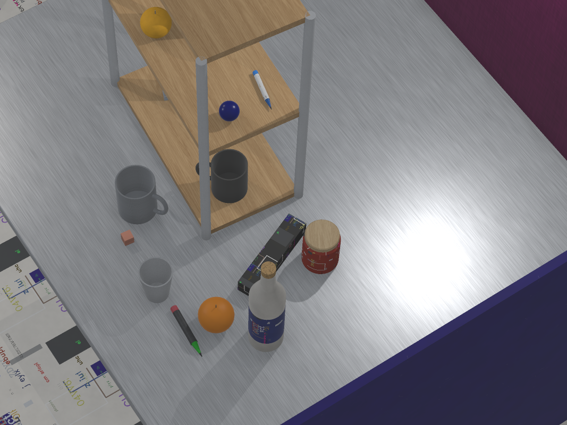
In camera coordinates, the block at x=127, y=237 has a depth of 3.5 m.
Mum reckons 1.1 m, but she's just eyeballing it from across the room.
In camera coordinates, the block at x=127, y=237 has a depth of 3.5 m.
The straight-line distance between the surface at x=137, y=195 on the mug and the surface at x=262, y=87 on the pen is 0.4 m.
